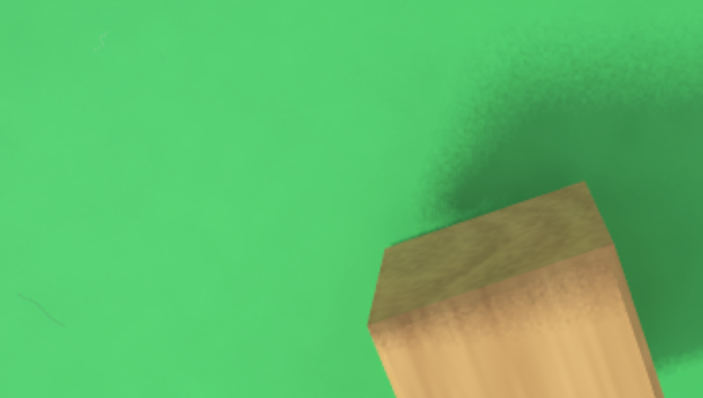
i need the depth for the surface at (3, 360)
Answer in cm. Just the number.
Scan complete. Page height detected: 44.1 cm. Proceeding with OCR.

19.8

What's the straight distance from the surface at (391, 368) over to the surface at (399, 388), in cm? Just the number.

0.4

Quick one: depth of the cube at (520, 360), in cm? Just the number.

14.5

